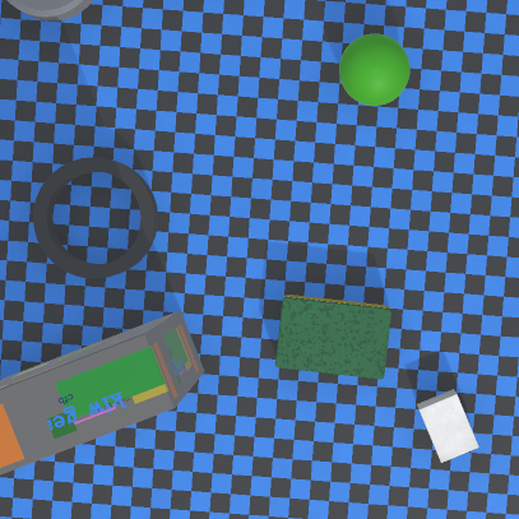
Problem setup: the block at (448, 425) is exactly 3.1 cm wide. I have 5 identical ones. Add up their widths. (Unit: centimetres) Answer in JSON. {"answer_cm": 15.5}
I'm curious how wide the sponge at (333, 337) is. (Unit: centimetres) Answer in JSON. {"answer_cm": 5.9}
